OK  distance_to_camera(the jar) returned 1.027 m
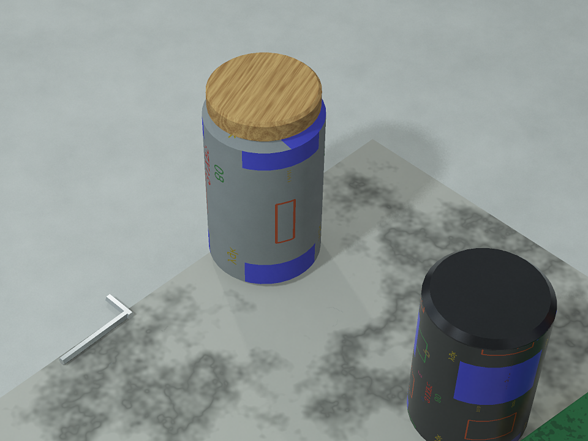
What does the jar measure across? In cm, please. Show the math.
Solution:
Depth ≈ 102.7 cm, as given
Edges: (204, 168), (323, 168)
Size in the image = 323 - 204 = 119 px
Focal length ≈ 1200 px
Actual size = depth × size in the image / focal length = 102.7 × 119 / 1200 = 10.2 cm
